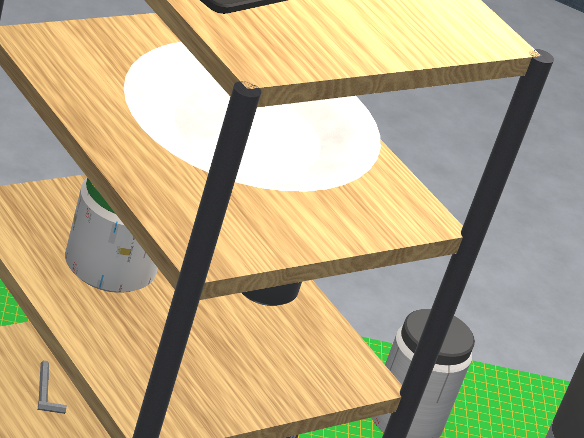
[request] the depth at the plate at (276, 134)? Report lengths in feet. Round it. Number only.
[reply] 6
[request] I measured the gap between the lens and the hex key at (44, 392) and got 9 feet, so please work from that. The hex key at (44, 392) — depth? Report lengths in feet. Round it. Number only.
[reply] 9
